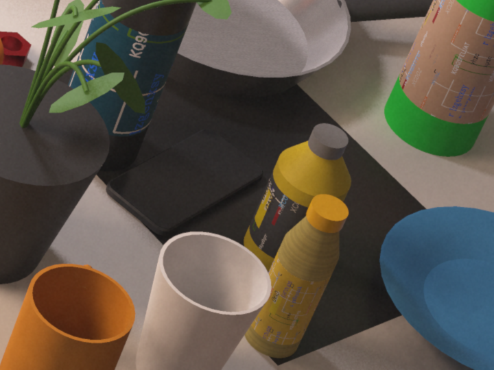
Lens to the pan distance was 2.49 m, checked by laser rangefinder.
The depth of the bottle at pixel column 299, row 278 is 2.08 m.
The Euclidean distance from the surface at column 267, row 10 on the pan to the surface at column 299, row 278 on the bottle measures 0.47 m.
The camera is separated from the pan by 2.49 m.
